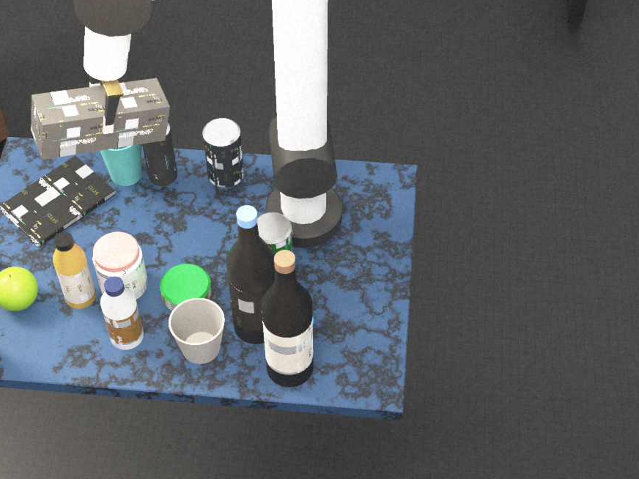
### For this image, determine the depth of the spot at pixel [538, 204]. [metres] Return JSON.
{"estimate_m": 2.91}

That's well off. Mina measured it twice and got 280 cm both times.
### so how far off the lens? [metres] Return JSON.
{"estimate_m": 2.8}

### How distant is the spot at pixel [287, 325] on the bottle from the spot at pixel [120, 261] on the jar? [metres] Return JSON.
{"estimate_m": 0.32}

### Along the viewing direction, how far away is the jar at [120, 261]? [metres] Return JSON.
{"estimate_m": 1.81}

